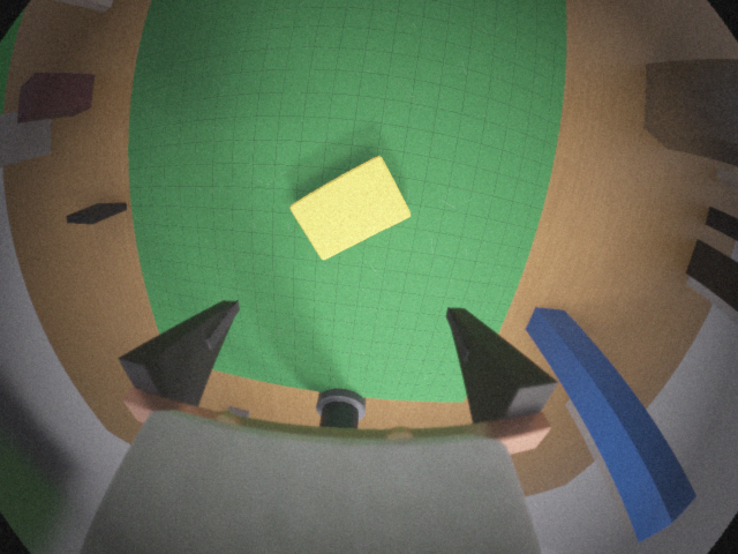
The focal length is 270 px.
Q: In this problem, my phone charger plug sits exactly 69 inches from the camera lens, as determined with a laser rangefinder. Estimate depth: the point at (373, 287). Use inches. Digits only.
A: 14
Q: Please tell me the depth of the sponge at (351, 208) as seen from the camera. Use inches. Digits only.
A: 11
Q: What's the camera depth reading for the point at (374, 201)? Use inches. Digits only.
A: 11
